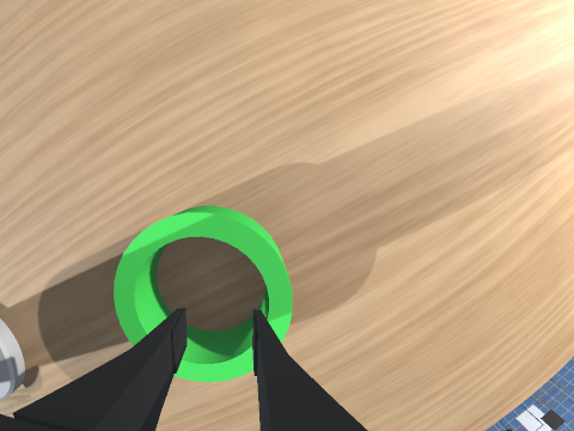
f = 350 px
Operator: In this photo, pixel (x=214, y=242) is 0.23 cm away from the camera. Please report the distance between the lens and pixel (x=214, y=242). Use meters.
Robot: Roughly 0.227 meters. The 0.23 cm figure must have the wrong number or unit.
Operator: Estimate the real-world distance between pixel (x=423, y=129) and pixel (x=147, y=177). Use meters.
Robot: 0.196 meters
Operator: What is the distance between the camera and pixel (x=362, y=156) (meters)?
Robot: 0.23 meters
